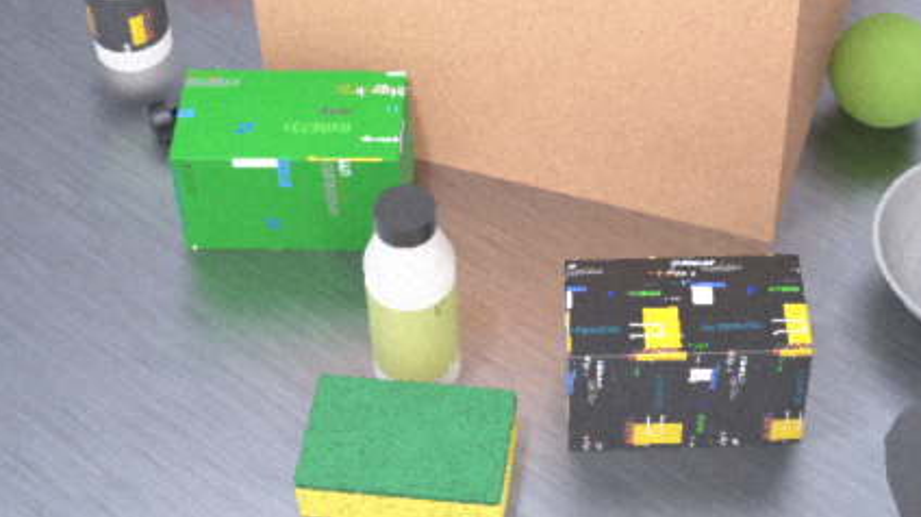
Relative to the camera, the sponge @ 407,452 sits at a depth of 97 cm.
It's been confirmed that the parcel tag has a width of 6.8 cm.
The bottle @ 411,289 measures 4 cm across.
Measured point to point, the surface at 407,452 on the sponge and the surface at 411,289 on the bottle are 8 cm apart.
